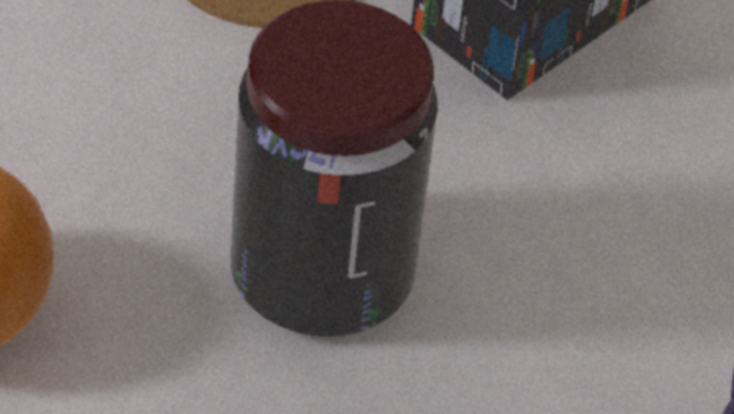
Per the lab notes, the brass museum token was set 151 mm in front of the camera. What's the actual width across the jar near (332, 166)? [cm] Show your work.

Depth ≈ 100.9 cm
Endpoints: (236, 163), (428, 173)
Size in the image = sqrt((428 - 236)^2 + (173 - 163)^2) = 192 px
Focal length ≈ 2670 px
True size = depth * size in the image / focal length = 100.9 * 192 / 2670 = 7.3 cm
